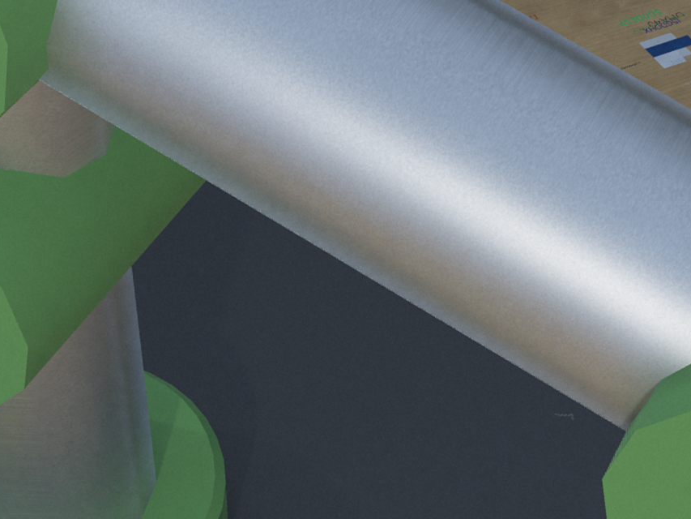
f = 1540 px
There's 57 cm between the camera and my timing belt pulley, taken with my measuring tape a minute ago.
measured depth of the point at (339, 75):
35 cm
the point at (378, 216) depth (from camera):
36 cm
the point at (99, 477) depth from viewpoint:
55 cm
